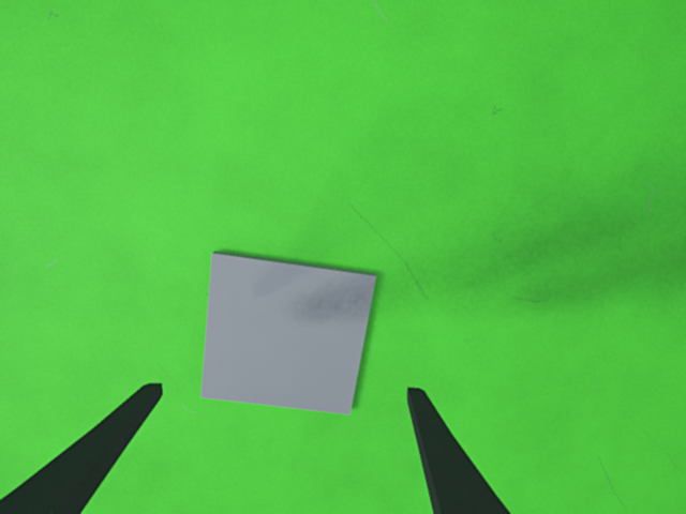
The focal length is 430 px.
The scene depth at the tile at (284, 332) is 140 millimetres.
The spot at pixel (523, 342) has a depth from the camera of 147 millimetres.
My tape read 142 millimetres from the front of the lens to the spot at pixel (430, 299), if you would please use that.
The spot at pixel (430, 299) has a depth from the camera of 142 millimetres.
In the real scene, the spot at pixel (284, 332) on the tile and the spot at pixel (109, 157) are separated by 75 millimetres, point to point.
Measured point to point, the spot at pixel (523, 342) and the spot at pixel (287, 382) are 82 millimetres apart.
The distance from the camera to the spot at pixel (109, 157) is 126 millimetres.
